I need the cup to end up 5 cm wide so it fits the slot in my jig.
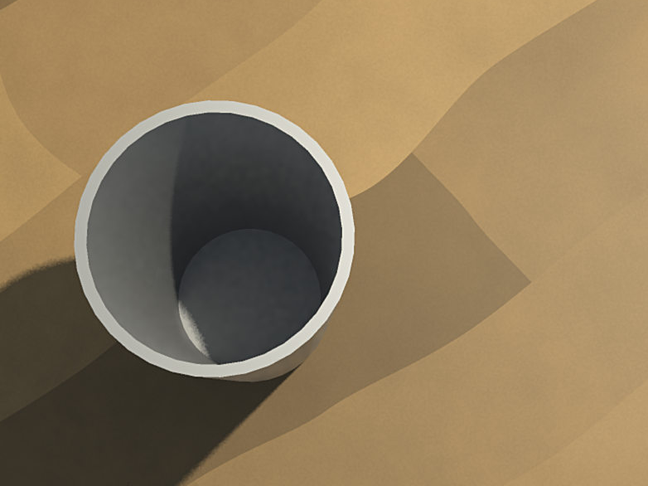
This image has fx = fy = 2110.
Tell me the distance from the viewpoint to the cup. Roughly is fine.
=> 62 cm
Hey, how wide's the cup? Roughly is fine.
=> 7 cm
